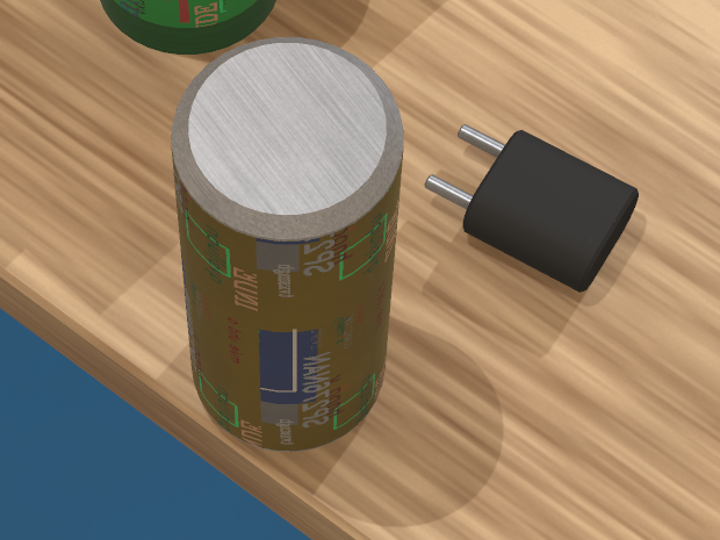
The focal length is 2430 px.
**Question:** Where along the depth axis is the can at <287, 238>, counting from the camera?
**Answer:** about 543 mm

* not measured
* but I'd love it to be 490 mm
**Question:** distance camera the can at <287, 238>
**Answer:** about 543 mm

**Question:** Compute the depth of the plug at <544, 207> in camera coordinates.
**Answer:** about 673 mm

